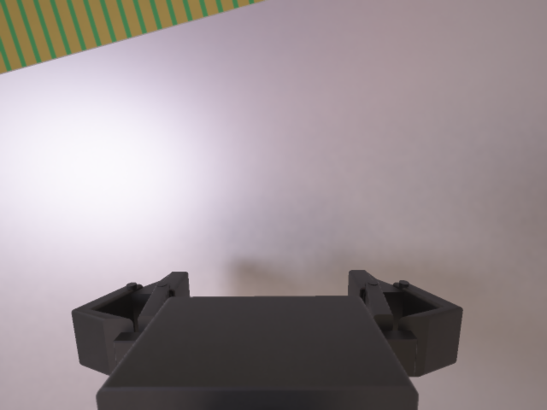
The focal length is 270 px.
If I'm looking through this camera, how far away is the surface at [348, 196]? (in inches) Looks like 7.4in.
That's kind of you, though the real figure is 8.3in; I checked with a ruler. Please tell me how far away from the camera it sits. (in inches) The depth is 8.3in.
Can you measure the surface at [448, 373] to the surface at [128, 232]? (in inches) It comes to 11.4in.
